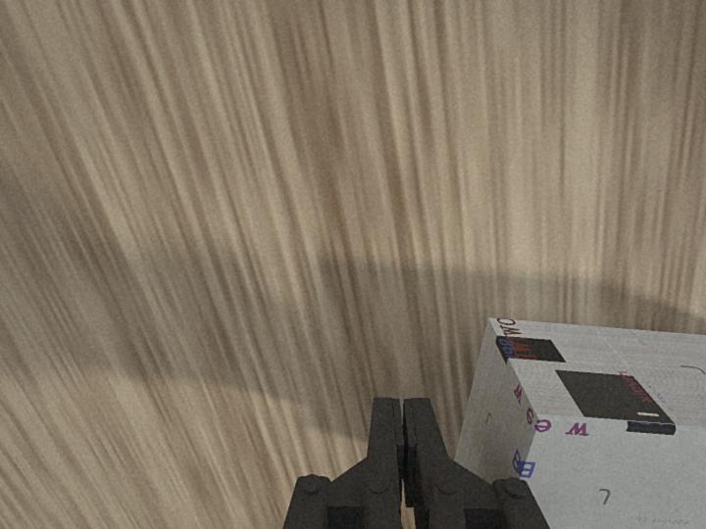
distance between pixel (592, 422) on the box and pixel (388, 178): 7.4 cm
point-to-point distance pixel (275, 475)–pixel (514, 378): 10.2 cm
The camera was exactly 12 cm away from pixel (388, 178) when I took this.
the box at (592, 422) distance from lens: 9.8 cm
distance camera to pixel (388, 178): 12 cm
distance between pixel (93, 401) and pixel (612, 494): 16.6 cm
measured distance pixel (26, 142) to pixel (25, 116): 0.7 cm
